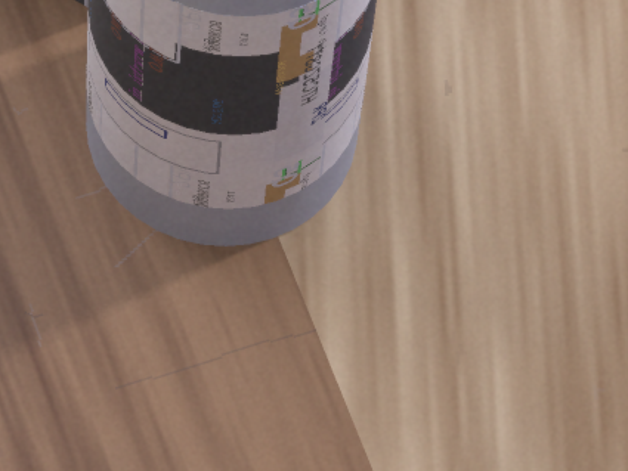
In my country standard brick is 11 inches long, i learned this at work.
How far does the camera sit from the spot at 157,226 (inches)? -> about 32.7 inches
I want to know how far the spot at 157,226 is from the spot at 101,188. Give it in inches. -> about 0.5 inches
